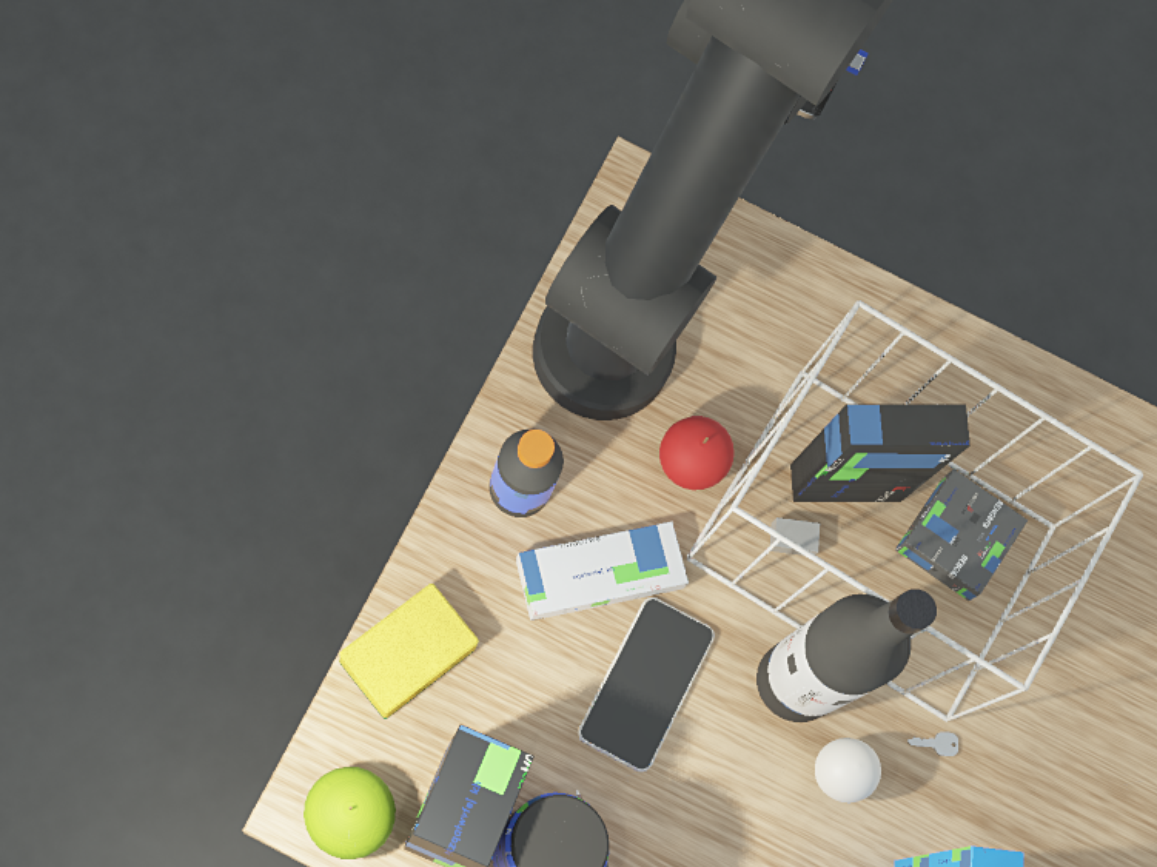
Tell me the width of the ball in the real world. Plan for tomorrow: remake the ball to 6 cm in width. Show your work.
Distance ≈ 138.5 cm
Edges: (815, 769), (880, 769)
Span in pixels = 880 - 815 = 65 px
Focal length ≈ 1600 px
True span = distance × span in pixels / focal length = 138.5 × 65 / 1600 = 5.6 cm
